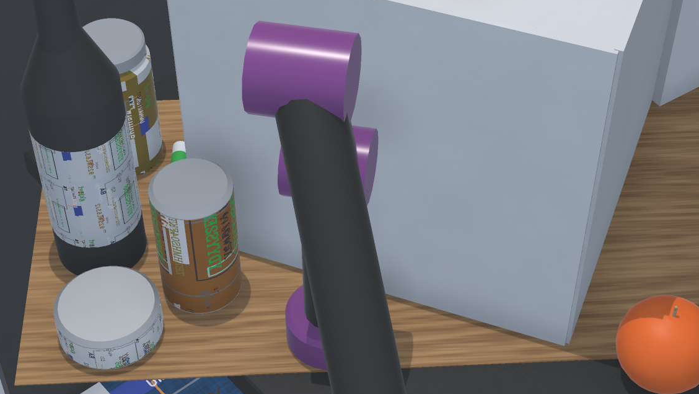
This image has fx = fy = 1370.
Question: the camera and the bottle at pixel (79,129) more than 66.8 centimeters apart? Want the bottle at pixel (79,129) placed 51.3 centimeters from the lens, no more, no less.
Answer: yes

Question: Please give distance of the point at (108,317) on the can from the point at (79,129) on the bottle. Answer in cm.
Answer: 15.5 centimeters

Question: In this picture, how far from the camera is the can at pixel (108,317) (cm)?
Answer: 108 centimeters

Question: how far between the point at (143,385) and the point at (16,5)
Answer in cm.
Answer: 67.3 centimeters

